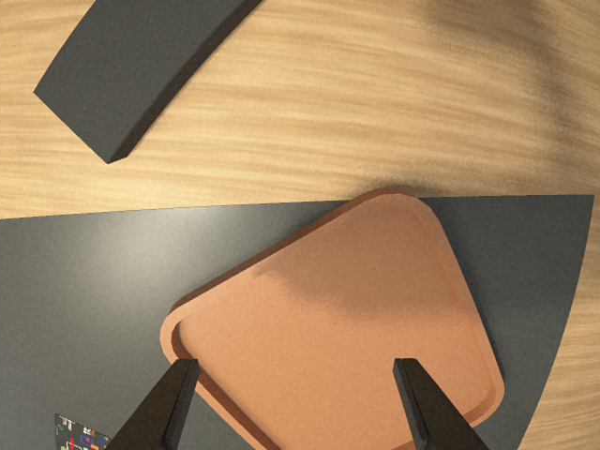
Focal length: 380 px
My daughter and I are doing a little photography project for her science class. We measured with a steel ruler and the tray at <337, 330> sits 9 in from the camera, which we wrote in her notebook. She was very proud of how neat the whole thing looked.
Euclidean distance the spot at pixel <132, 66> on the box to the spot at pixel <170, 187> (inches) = 3
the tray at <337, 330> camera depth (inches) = 9
